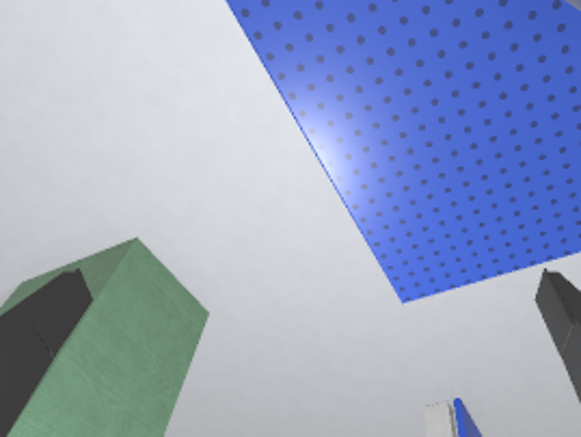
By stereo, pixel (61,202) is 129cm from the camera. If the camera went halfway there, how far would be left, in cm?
64.5cm
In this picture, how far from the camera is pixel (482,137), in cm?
About 22.5cm
